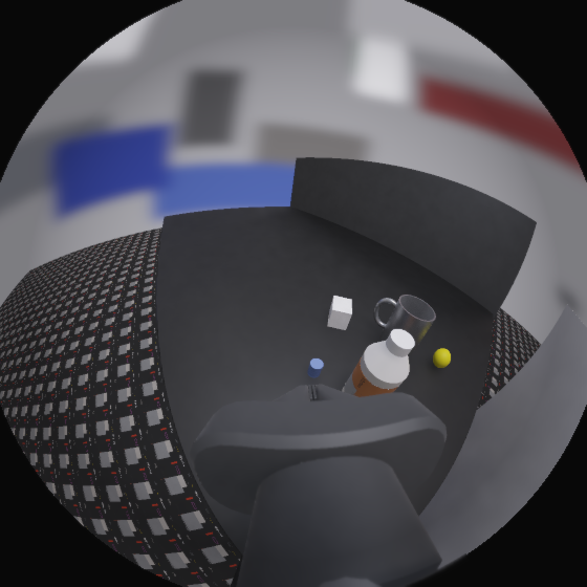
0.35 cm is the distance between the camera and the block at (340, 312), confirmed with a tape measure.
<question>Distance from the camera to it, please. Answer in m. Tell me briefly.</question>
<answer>I think there's been a mix-up: it looks like 0.352 m, not 0.35 cm.</answer>
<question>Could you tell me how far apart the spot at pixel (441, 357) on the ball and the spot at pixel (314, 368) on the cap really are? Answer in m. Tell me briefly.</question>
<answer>I'd say 0.251 m.</answer>
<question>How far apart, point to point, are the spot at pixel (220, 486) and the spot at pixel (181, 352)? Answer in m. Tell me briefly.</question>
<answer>Just about 0.277 m.</answer>
